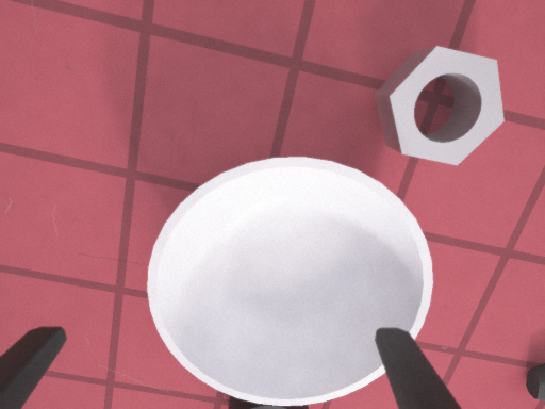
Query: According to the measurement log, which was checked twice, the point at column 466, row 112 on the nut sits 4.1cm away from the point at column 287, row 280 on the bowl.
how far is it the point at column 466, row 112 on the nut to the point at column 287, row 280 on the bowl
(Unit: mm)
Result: I get 41 mm.
